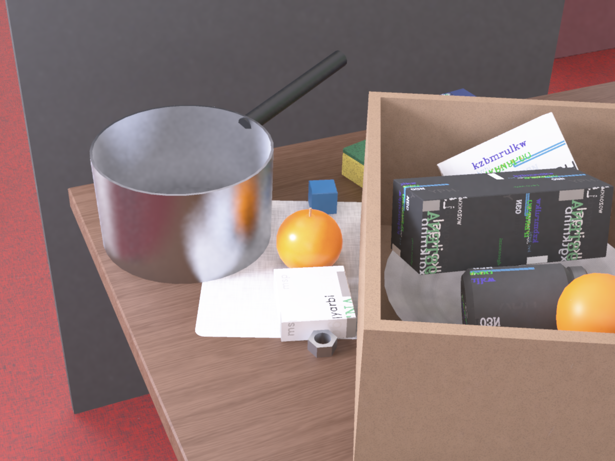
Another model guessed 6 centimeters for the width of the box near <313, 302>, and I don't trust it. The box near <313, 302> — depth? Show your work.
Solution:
True size ≈ 7.7 cm
Edge pixels: (276, 305), (352, 301)
Size in pixels = √((352 - 276)² + (305 - 301)²) = 76 px
Focal length ≈ 950 px
Distance from the camera = focal length × true size / size in pixels = 950 × 7.7 / 76 = 96.2 cm
